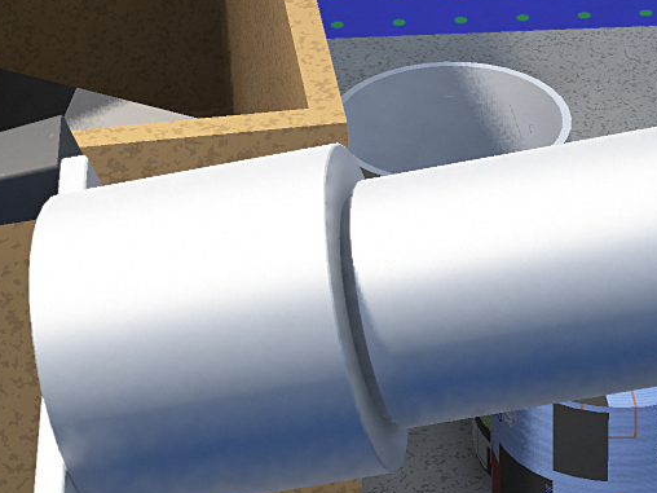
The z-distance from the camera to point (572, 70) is 1176 millimetres.
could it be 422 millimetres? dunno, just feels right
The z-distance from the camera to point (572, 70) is 1176 millimetres.
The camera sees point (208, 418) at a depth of 528 millimetres.
